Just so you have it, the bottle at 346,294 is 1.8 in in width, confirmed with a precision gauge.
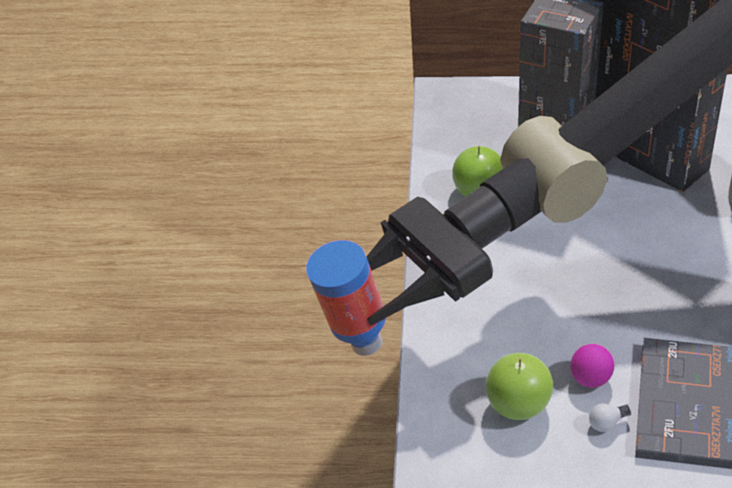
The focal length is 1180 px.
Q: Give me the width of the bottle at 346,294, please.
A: 1.8 in
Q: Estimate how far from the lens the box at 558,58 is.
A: 43.3 in
